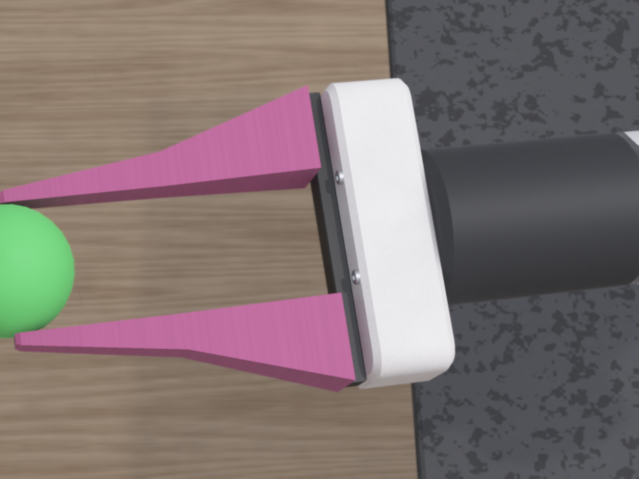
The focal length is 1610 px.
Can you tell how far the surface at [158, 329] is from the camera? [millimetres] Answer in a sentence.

The surface at [158, 329] has a depth from the camera of 514 millimetres.

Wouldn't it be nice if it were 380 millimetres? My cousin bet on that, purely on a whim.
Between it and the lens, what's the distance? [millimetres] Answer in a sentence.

The distance from the camera to the surface at [158, 329] is 514 millimetres.

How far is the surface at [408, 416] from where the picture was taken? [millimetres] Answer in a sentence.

The surface at [408, 416] is at a depth of 1506 millimetres.

